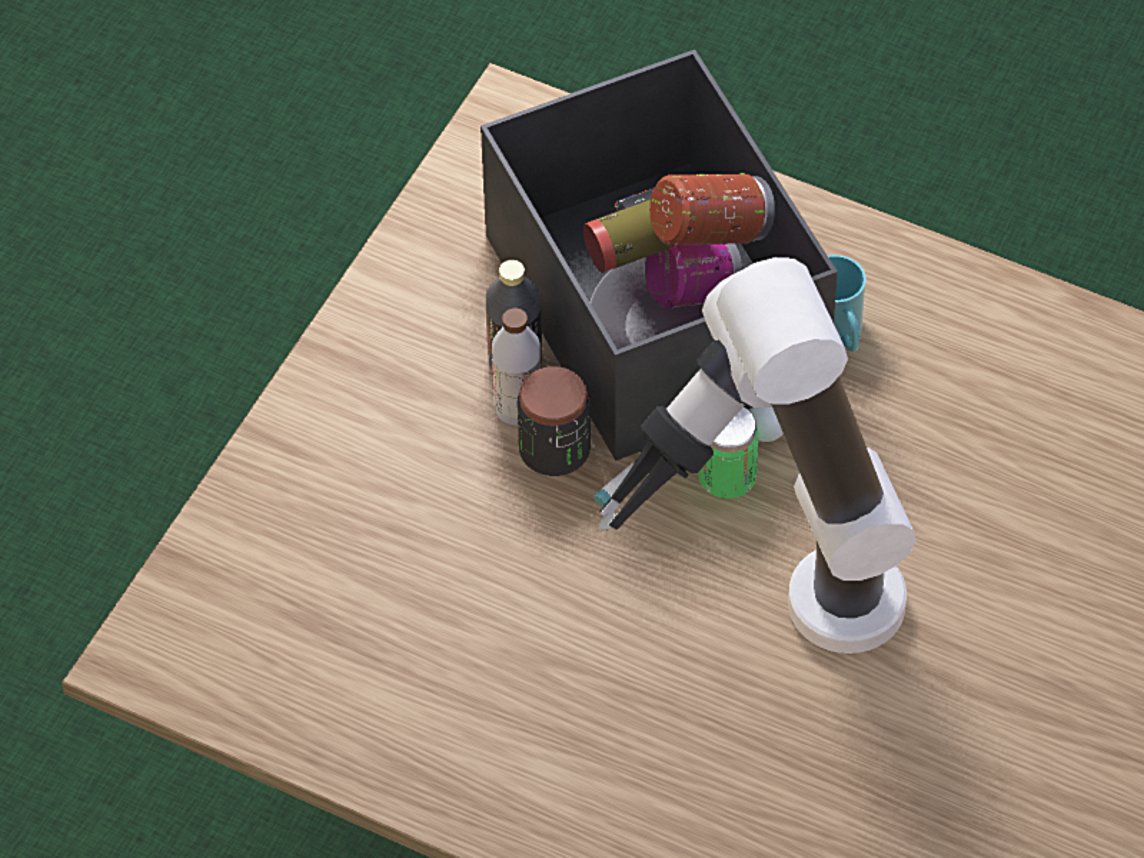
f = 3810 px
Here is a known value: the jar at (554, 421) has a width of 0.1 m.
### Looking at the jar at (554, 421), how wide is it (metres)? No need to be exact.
0.1 m.

